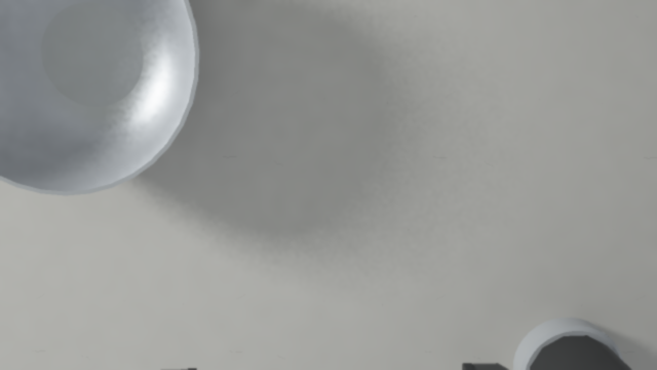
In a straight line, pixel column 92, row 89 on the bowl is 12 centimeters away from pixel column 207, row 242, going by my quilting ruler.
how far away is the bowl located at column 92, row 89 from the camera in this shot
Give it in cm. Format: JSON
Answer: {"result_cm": 34.2}
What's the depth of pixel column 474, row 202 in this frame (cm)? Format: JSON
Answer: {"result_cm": 36}
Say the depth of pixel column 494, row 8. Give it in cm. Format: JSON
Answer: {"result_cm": 33.6}
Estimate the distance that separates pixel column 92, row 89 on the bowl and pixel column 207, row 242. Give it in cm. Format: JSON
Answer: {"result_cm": 12}
